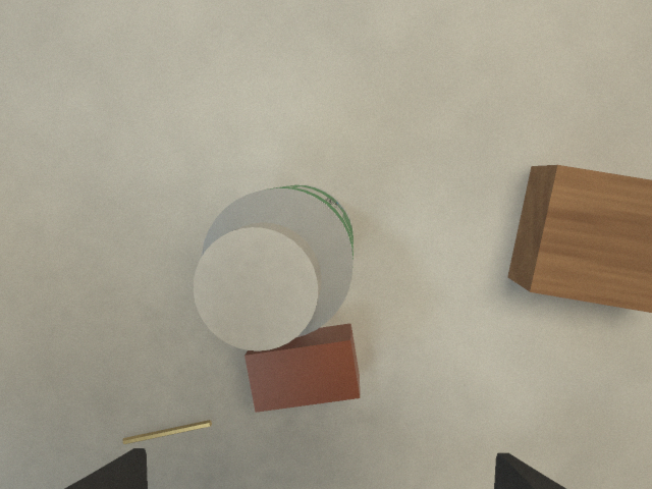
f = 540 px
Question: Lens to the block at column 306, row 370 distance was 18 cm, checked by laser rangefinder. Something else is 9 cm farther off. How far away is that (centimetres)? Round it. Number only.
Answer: 27

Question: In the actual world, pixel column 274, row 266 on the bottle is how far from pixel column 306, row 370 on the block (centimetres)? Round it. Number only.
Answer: 9

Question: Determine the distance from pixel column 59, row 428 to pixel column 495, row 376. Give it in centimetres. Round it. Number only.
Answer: 17

